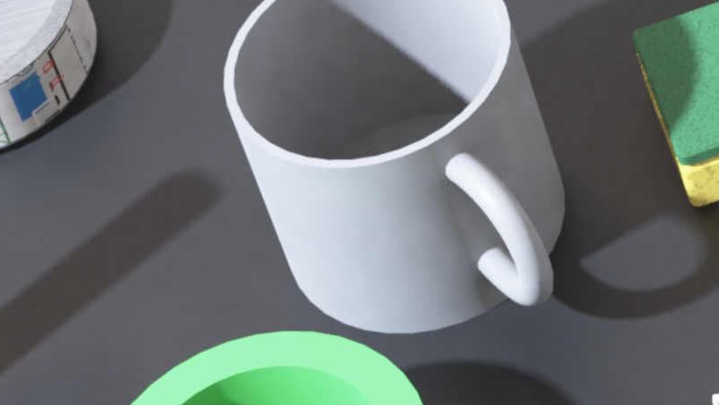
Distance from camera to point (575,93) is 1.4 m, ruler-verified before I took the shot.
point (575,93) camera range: 1.4 m
